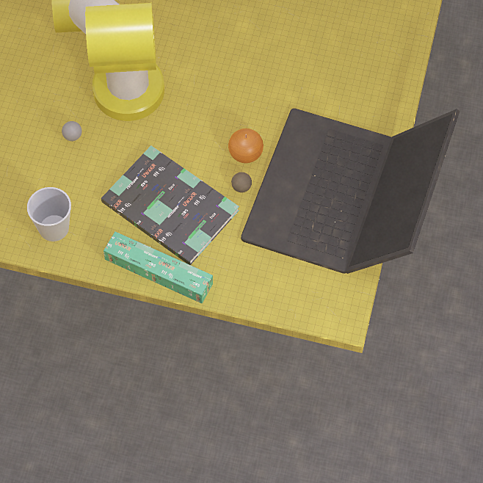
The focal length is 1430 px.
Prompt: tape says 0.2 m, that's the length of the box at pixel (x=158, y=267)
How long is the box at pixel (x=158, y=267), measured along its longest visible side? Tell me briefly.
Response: Using the given value, 0.2 m.

